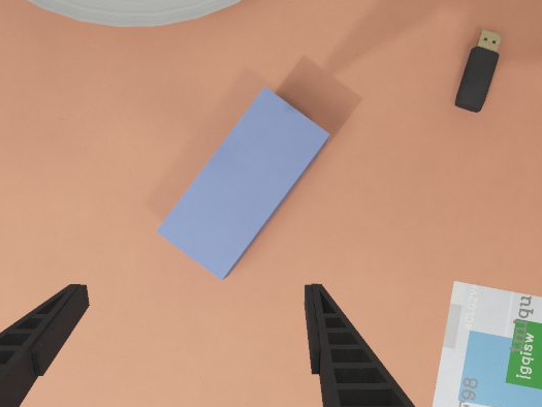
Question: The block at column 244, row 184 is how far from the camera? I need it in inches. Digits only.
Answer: 10.7

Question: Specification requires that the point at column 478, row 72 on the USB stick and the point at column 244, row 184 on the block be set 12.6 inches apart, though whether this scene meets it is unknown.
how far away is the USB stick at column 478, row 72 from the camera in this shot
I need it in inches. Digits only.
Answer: 11.6

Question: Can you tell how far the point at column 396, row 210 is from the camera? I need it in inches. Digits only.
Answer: 11.9

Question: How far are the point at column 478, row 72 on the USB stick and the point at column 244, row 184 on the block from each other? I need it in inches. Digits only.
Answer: 6

